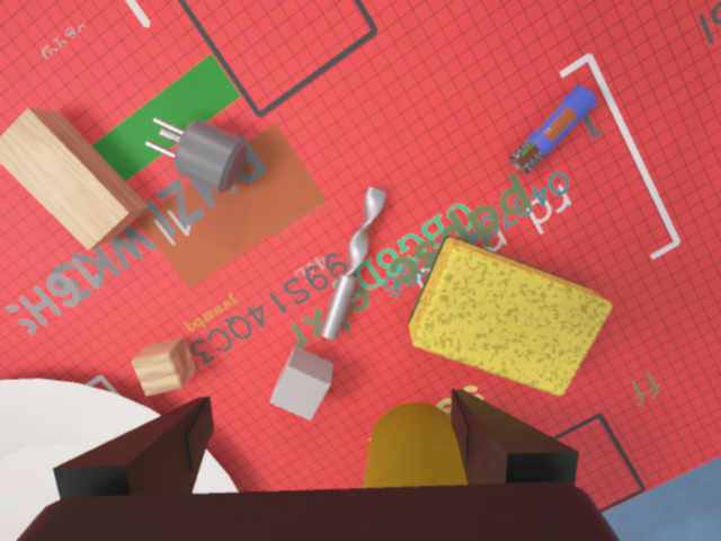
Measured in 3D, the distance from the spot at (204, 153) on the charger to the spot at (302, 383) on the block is 0.139 m.
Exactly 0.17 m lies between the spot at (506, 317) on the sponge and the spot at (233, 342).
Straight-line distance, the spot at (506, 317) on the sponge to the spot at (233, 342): 0.17 m.
